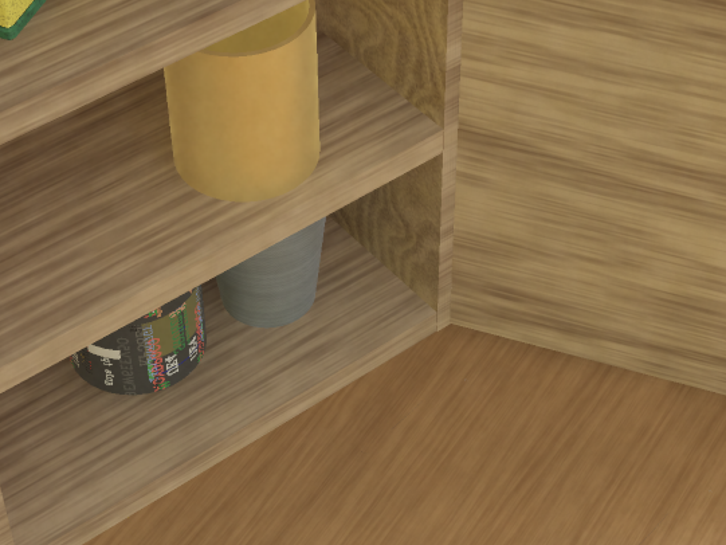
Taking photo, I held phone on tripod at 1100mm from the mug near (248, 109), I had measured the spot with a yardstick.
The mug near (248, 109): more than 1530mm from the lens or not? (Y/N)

N

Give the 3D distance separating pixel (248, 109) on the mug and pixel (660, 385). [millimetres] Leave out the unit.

398

